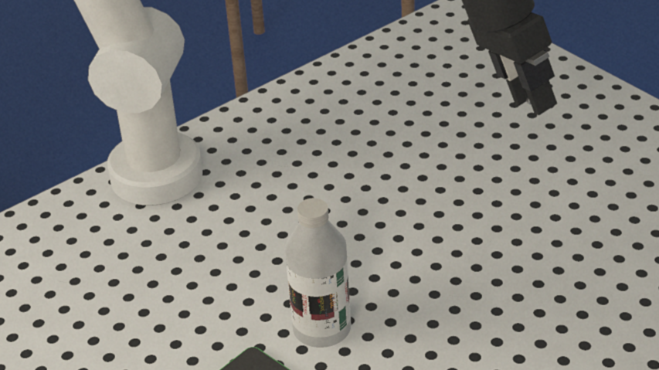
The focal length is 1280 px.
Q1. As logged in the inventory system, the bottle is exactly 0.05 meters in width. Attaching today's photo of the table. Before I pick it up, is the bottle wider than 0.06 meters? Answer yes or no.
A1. no

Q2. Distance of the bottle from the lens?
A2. 1.06 meters

